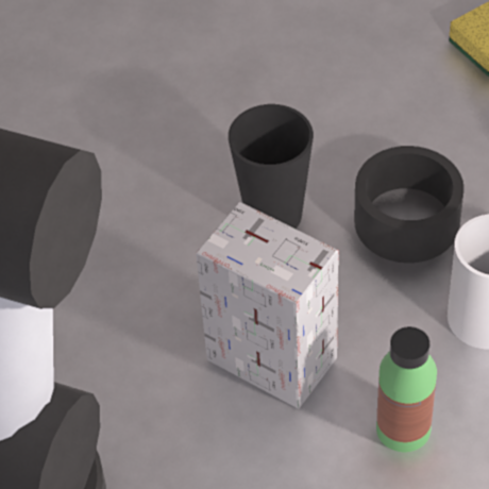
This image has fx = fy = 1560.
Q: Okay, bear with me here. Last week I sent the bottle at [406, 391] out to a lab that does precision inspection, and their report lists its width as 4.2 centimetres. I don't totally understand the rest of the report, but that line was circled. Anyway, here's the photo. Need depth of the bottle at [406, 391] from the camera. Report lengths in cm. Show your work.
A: Real span = 4.2 cm (given)
Endpoints: (379, 387), (434, 390)
Apparent span = √((434 - 379)² + (390 - 387)²) = 55 px
Distance = focal length × real span / apparent span = 1560 × 4.2 / 55 = 119.1 cm
